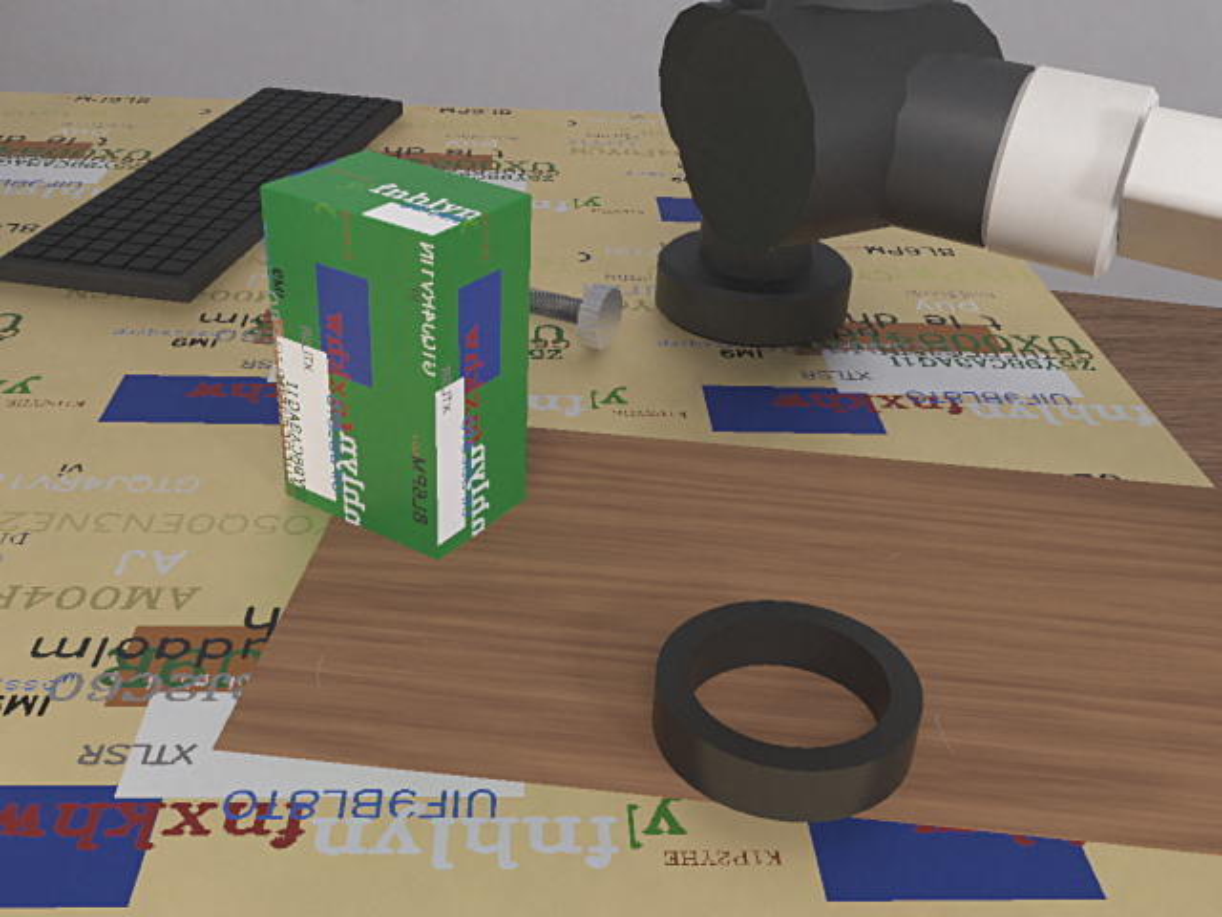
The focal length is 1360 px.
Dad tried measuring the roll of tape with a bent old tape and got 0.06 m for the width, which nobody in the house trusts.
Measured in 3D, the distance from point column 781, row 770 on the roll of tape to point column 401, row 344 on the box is 0.23 m.
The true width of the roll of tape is 0.09 m.
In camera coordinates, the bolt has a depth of 0.79 m.
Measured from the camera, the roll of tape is 0.47 m away.
